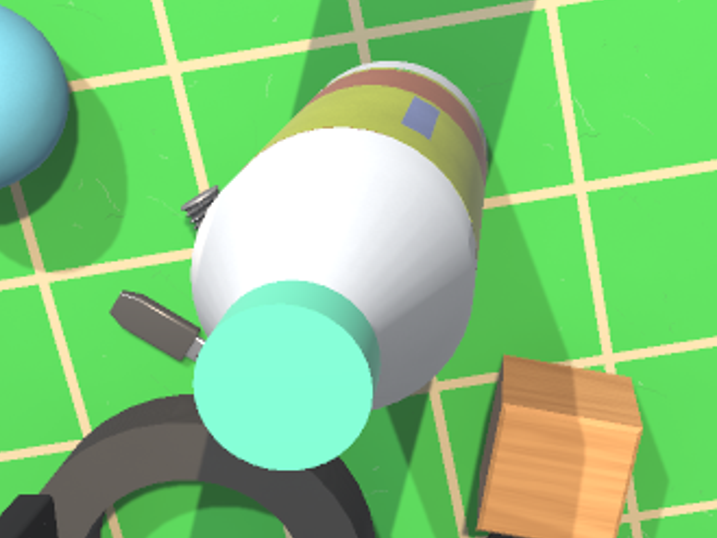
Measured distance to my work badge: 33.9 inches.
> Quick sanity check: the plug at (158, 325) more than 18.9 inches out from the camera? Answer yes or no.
No
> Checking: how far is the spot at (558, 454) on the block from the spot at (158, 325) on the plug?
5.4 inches
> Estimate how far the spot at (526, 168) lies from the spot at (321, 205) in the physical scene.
6.2 inches
